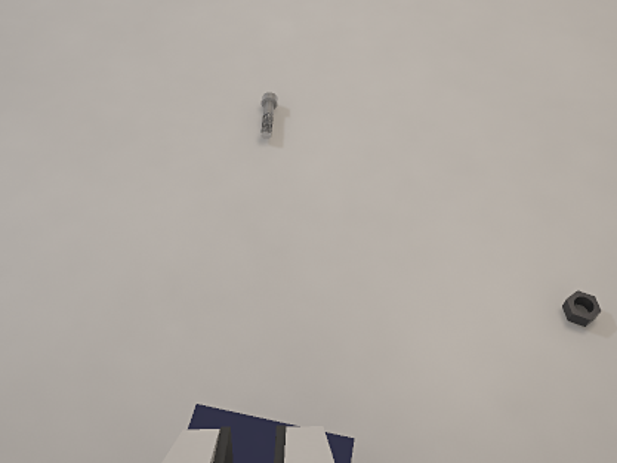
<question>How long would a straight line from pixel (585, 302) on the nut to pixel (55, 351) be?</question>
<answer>23.4 cm.</answer>
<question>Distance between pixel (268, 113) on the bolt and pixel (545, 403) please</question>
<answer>20.3 cm.</answer>
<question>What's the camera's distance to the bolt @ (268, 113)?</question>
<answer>34.4 cm.</answer>
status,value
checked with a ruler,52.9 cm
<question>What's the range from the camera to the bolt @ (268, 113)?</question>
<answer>52.9 cm.</answer>
